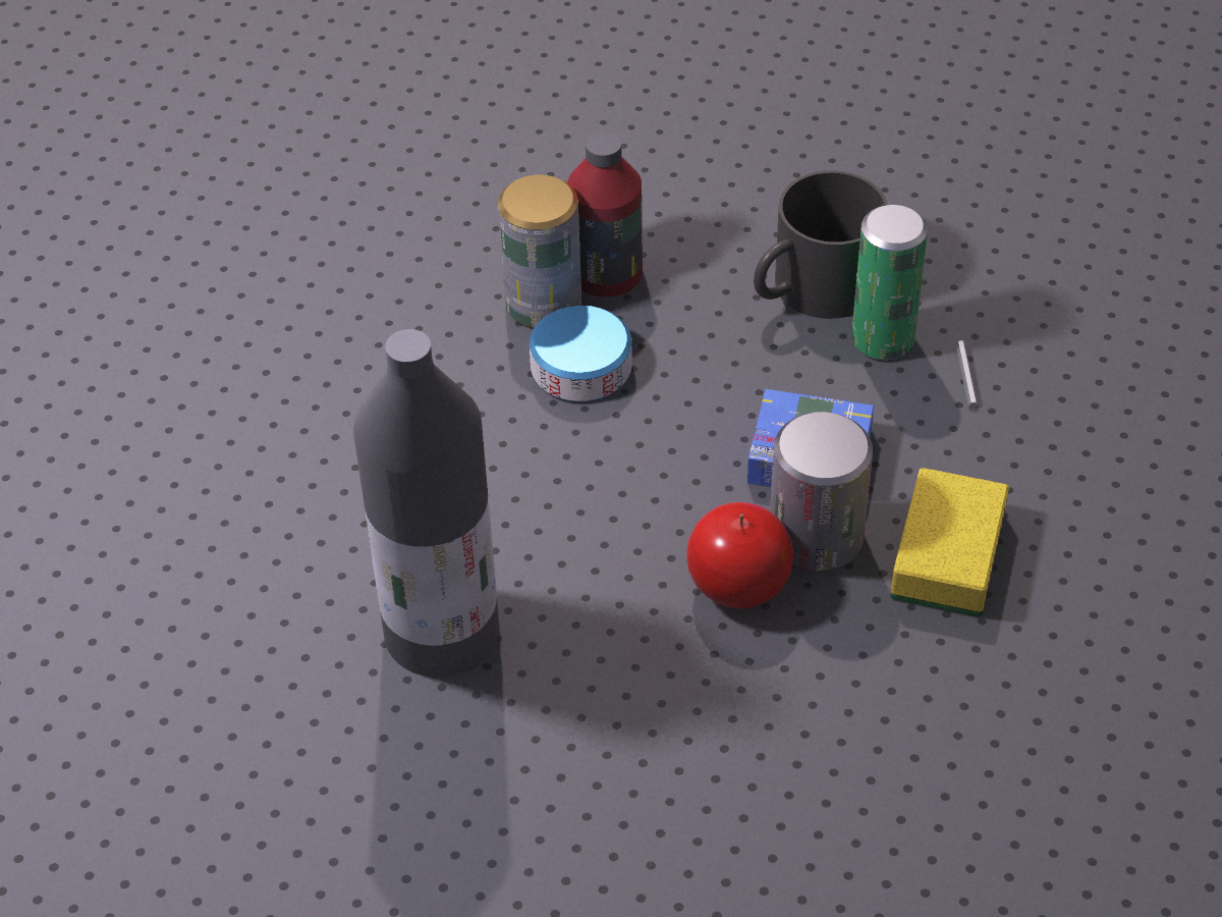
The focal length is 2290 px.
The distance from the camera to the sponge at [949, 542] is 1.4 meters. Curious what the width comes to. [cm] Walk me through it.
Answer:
Distance ≈ 140.0 cm (your figure)
Edges: (904, 531), (995, 552)
Size in pixels = sqrt((995 - 904)^2 + (552 - 531)^2) = 93 px
Physical size = distance * size in pixels / focal length = 140.0 * 93 / 2290 = 5.7 cm
